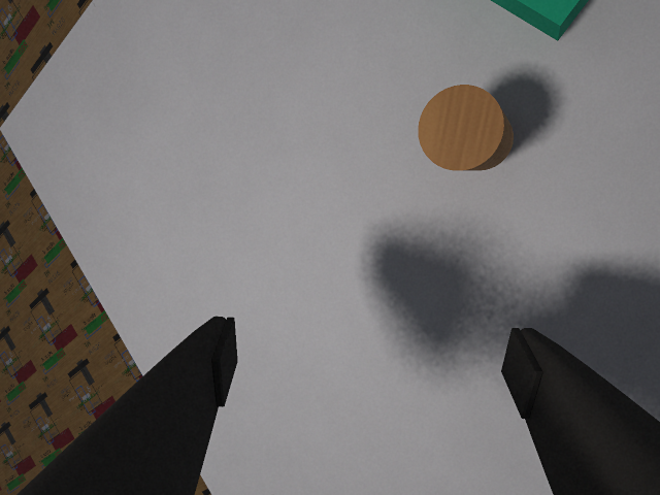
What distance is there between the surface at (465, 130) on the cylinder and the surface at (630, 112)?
Approx. 3.3 inches
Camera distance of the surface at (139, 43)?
Approx. 10.8 inches
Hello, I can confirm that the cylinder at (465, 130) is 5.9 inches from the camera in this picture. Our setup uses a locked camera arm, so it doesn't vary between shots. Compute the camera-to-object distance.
5.9 inches
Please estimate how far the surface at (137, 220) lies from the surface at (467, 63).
Approx. 8.2 inches
